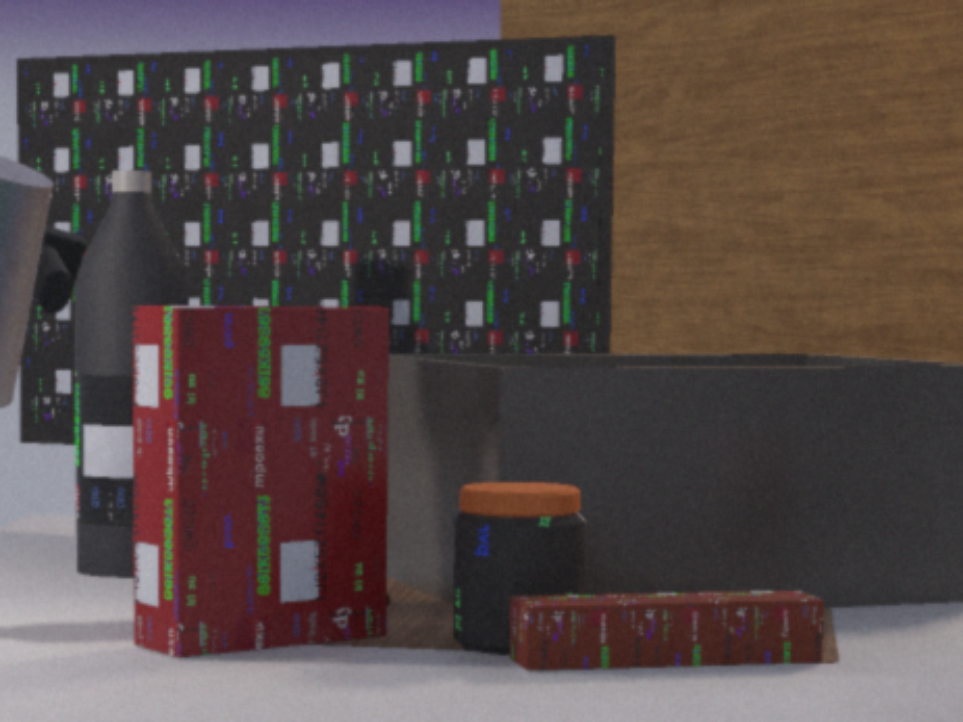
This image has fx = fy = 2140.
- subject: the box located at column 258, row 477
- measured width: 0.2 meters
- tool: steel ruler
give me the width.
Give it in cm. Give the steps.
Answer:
Real size: about 20.0 cm, as given
There's nothing to calculate: the width is 20.0 cm.
